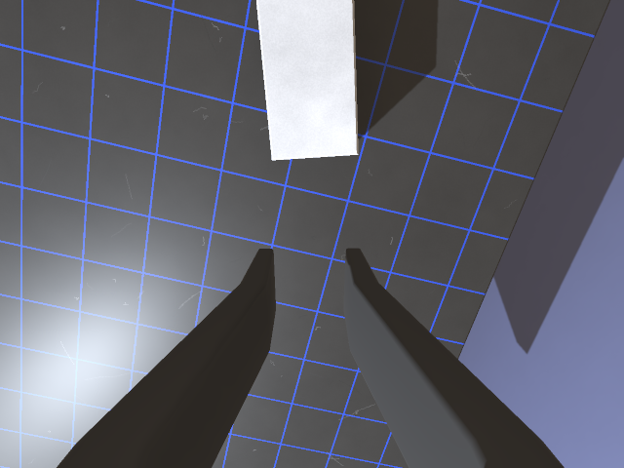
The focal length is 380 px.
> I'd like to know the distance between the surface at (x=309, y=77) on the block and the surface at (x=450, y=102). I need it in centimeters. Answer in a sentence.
I get 10 cm.
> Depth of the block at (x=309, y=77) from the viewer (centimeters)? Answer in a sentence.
That's 19 cm.
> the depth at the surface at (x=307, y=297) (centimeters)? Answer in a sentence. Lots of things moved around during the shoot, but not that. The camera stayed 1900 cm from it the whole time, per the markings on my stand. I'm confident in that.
That 1900 cm doesn't fit this picture. I'd estimate 28 cm.
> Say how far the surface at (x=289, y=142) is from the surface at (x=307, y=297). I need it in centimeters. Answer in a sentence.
They're about 12 cm apart.
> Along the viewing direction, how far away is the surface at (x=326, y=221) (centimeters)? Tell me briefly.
Roughly 26 cm.
